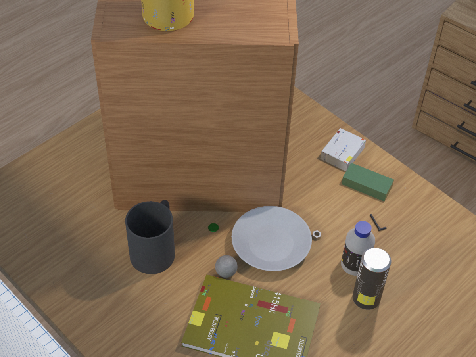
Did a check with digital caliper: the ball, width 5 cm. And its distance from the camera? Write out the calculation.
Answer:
Real size ≈ 5.0 cm (from the question)
Edge pixels: (218, 274), (234, 258)
Apparent size = √((234 - 218)² + (274 - 258)²) = 23 px
Focal length ≈ 840 px
Distance from the camera = focal length × real size / apparent size = 840 × 5.0 / 23 = 182.6 cm
